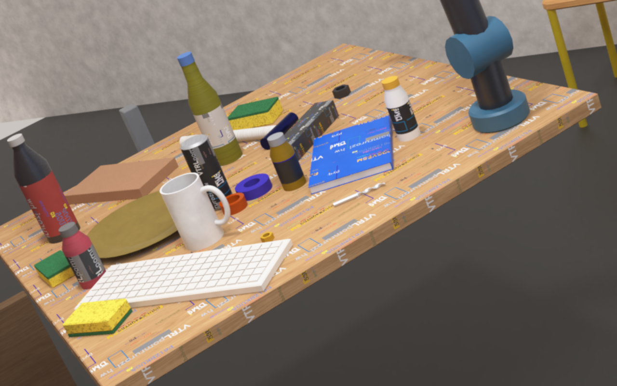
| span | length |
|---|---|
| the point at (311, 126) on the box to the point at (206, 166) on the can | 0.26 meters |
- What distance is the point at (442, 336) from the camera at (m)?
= 2.9
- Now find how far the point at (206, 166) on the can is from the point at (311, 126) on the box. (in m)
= 0.26
